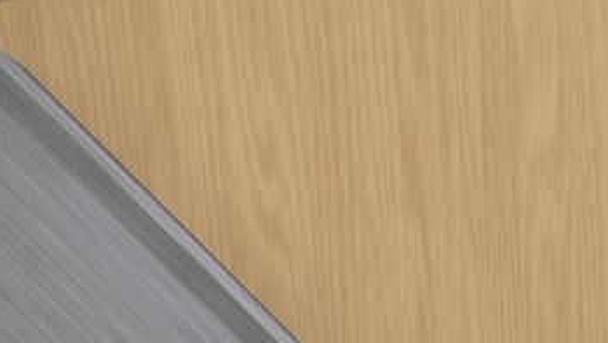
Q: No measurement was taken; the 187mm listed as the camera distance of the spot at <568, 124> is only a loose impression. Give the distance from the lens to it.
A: 282mm.
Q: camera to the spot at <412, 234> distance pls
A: 266mm.
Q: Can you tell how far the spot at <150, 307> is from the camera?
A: 235mm.
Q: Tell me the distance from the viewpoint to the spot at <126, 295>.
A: 233mm.
